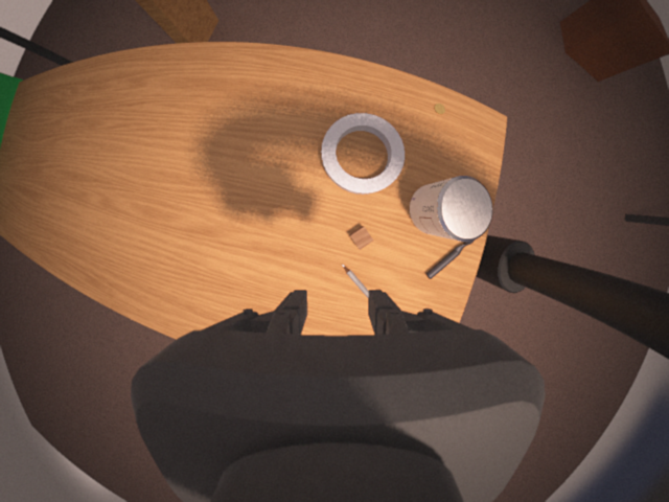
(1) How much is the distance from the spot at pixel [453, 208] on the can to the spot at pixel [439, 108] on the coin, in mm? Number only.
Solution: 199
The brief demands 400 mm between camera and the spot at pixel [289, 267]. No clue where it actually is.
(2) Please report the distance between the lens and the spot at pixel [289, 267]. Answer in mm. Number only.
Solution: 378
